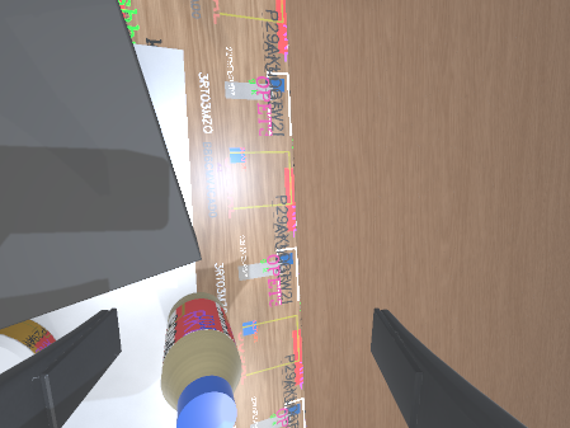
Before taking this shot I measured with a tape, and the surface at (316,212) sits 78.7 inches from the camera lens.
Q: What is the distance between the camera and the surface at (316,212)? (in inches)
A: 78.7 inches.
